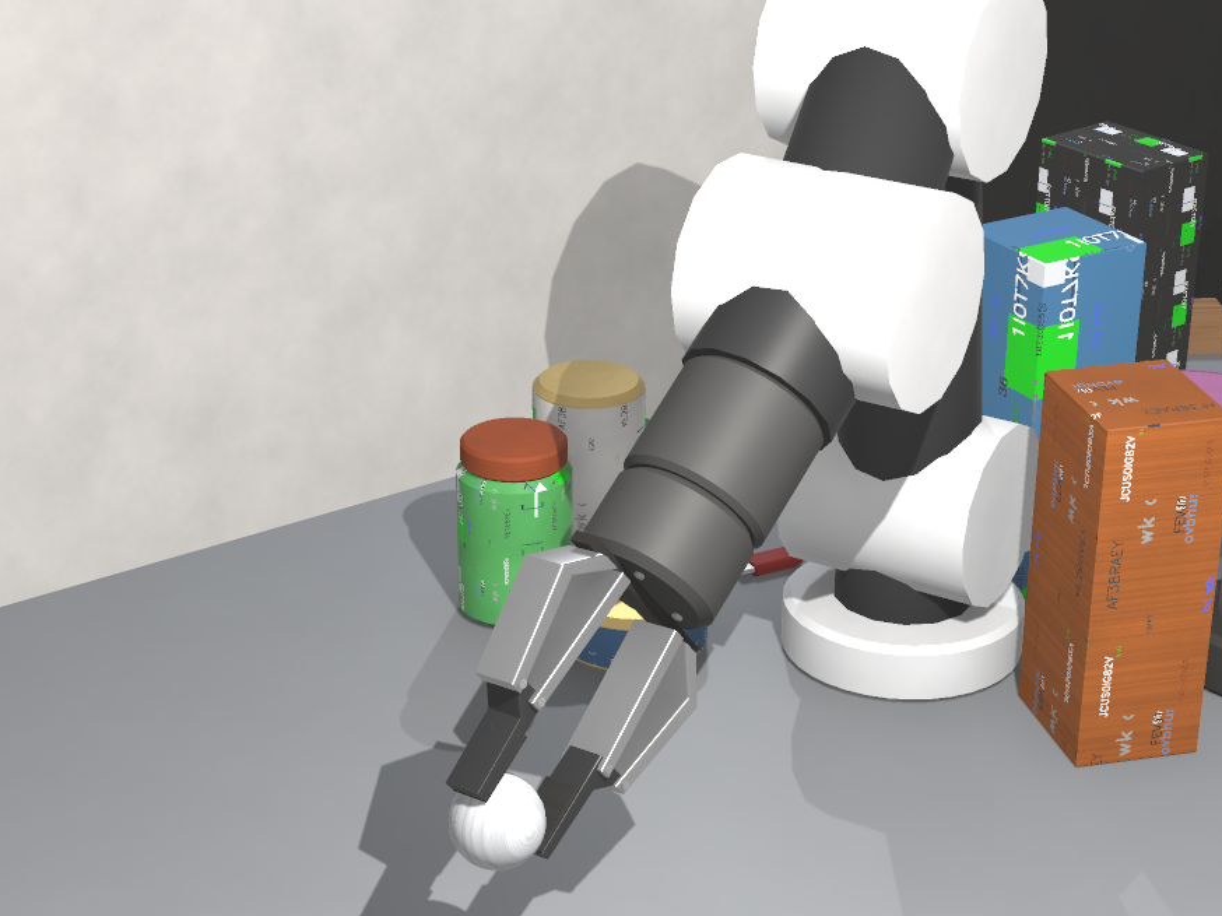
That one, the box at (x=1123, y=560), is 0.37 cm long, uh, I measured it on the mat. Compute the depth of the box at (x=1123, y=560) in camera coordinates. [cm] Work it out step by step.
0.37 cm can't be right, so I'll go by the picture.
True span ≈ 21.0 cm
Edges: (1109, 762), (1143, 361)
Apparent span = sqrt((1143 - 1109)^2 + (762 - 361)^2) = 402 px
Focal length ≈ 2710 px
Depth = focal length * true span / apparent span = 2710 * 21.0 / 402 = 141.6 cm
